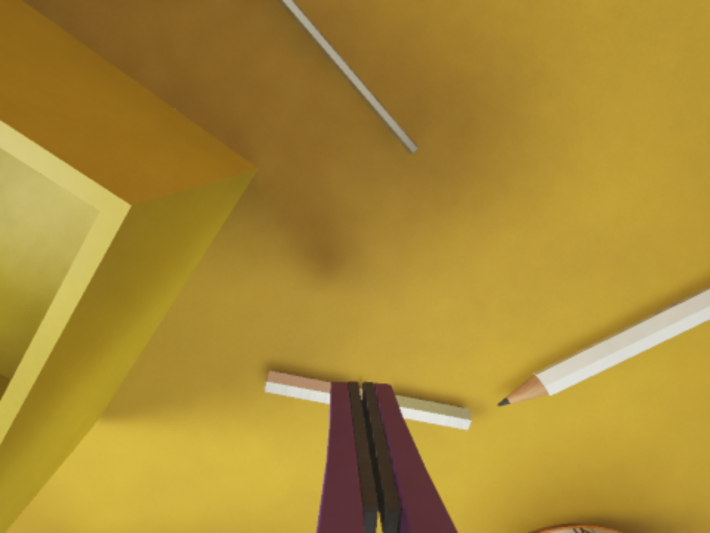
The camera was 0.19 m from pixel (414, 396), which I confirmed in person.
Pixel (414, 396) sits 0.19 m from the camera.
